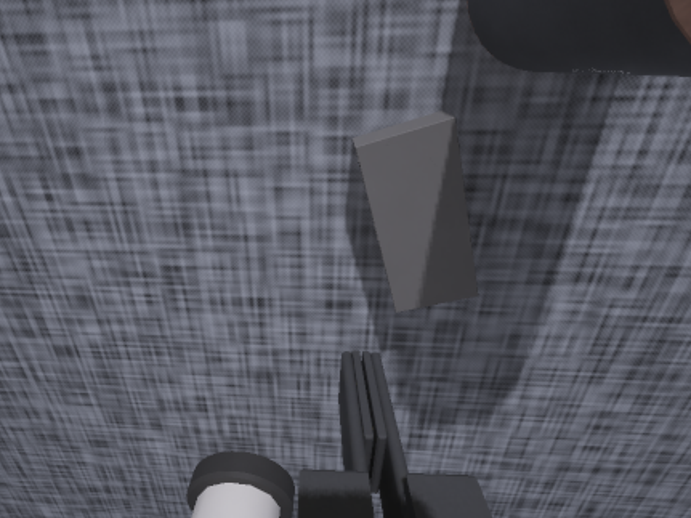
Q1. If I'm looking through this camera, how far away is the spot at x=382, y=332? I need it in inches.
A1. 9.6 in

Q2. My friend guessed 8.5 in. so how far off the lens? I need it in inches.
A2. 9.6 in

